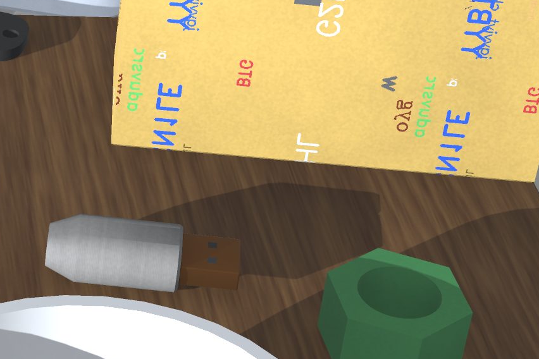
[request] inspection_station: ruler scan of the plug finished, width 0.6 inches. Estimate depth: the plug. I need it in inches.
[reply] It's 17.5 inches away.
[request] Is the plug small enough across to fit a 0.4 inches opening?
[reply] No.
